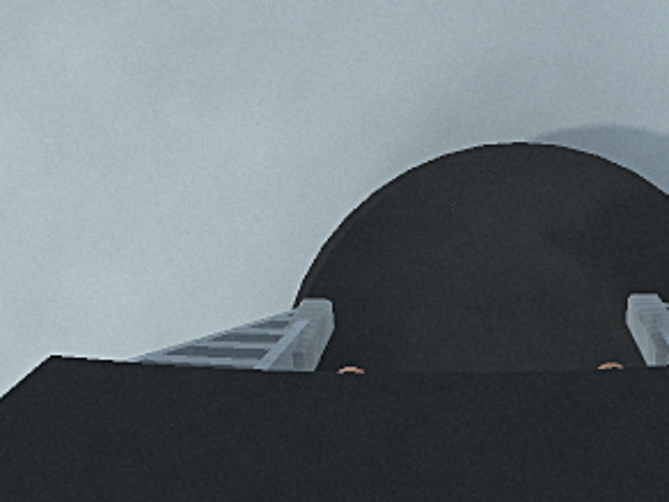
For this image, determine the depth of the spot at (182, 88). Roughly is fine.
Roughly 0.26 m
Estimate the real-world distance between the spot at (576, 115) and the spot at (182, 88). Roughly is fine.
Roughly 0.15 m
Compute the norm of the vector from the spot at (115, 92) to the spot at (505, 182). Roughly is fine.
Roughly 0.17 m
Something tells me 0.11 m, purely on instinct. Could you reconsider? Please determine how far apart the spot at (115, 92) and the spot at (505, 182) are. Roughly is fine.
Roughly 0.17 m
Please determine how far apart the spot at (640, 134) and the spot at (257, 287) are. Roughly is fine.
Roughly 0.13 m
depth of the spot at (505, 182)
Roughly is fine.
Roughly 0.18 m
